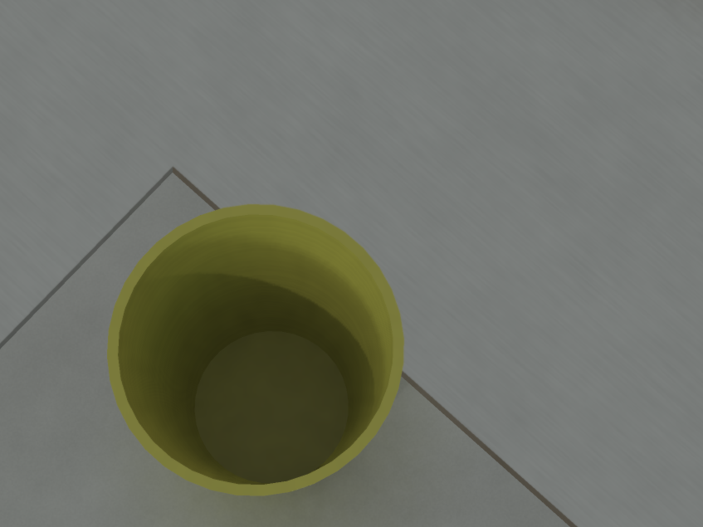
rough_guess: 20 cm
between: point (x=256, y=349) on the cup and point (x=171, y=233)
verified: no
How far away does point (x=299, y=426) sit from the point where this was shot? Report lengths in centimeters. about 57.6 cm
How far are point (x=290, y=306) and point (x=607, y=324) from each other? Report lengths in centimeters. about 94.5 cm
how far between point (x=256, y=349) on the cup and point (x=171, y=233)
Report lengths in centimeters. about 10.6 cm
